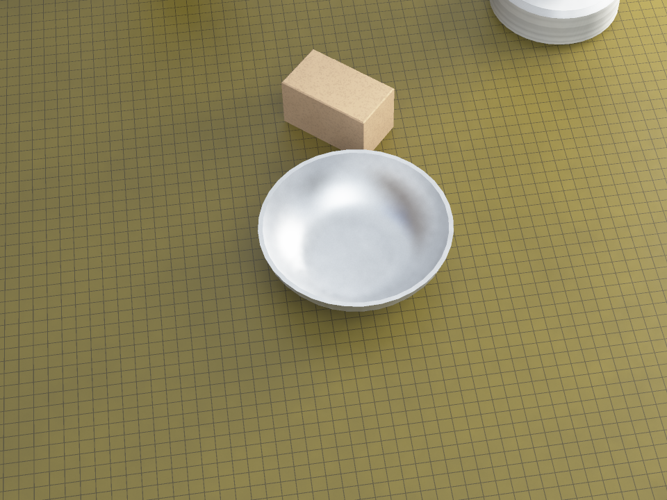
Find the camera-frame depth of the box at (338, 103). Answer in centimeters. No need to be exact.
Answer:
~93 cm
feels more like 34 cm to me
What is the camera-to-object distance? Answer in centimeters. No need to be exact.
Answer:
~93 cm
